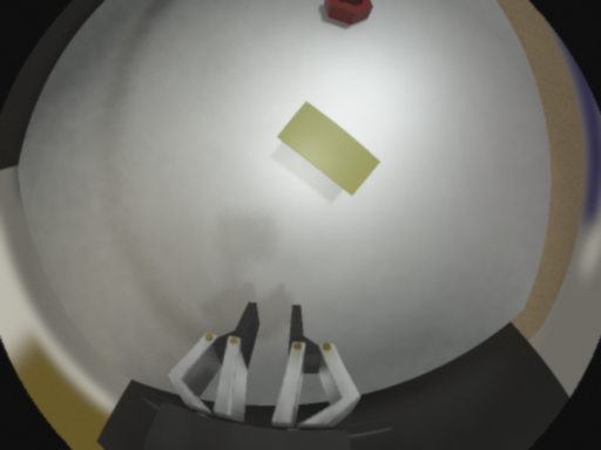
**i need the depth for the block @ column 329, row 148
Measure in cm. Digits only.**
12.1

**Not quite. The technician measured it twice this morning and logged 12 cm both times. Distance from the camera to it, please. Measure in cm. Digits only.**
12

